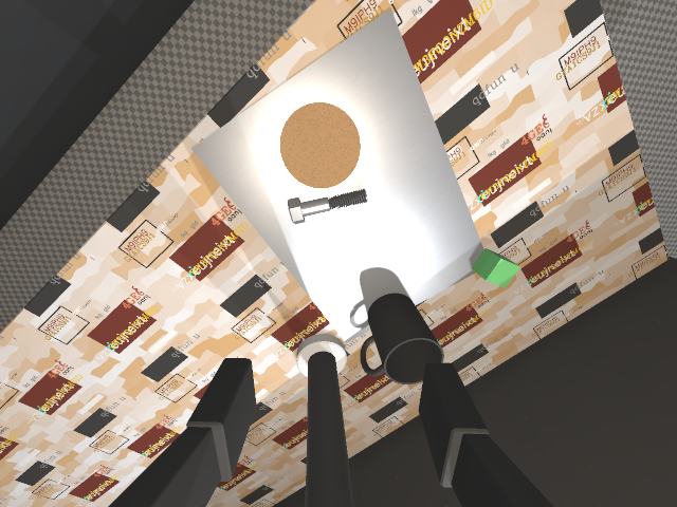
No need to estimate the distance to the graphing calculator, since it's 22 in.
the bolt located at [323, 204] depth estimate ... 14 in
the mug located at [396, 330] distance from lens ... 15 in
